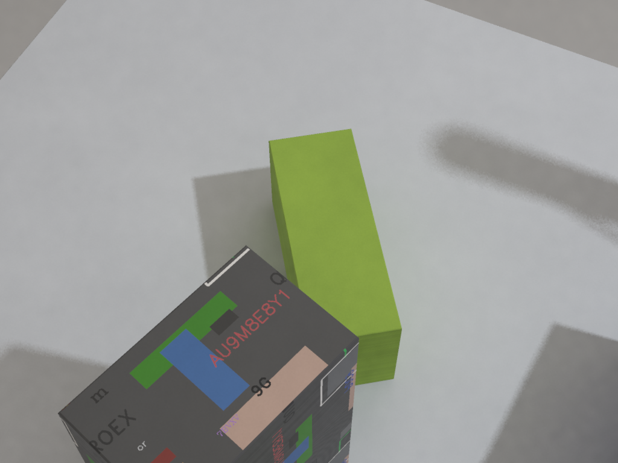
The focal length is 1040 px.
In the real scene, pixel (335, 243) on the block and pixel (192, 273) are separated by 0.104 m, point to point.
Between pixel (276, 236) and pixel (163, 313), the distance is 0.082 m.
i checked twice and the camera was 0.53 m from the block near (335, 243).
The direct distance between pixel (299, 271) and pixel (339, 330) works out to 0.13 m.
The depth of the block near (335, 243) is 0.53 m.
